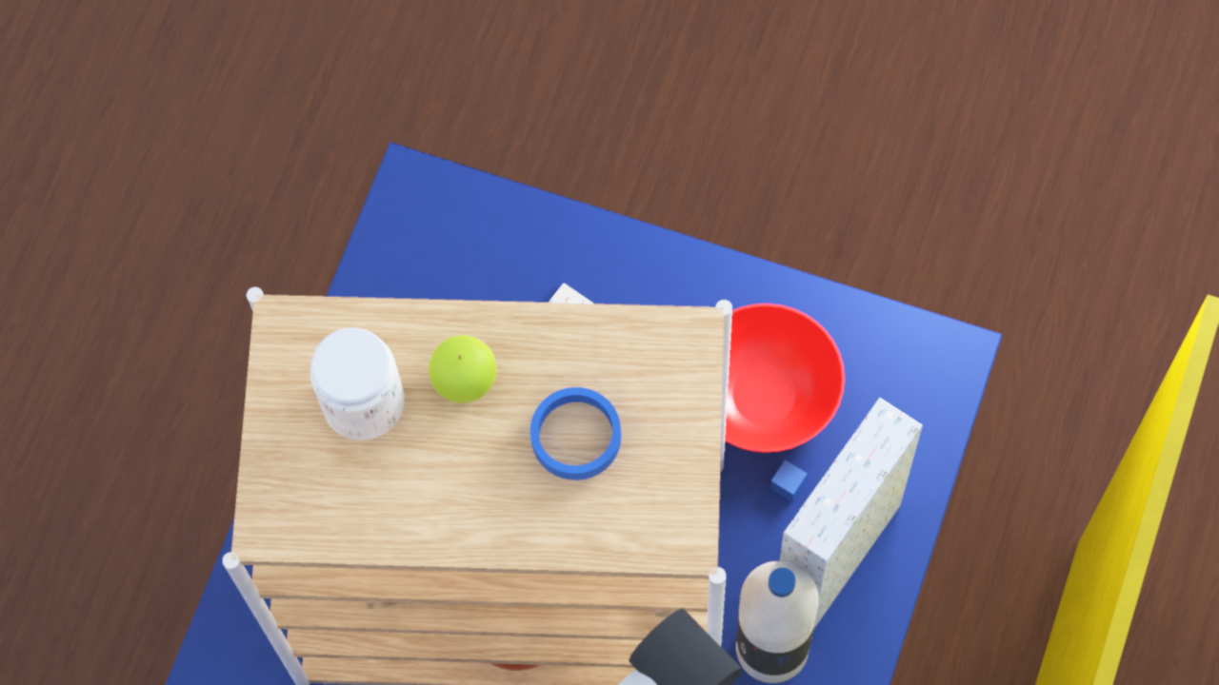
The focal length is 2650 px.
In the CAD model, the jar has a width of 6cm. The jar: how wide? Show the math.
Real span = 6.0 cm (as stated)
There's nothing to calculate: the width is 6.0 cm.
